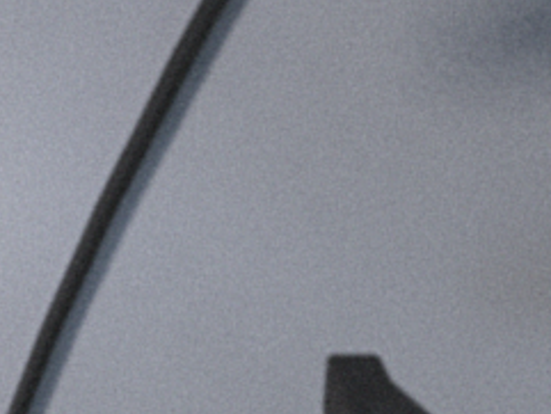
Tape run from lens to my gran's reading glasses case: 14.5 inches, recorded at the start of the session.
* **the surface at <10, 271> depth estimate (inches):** 7.3
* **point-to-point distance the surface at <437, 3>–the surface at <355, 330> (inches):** 2
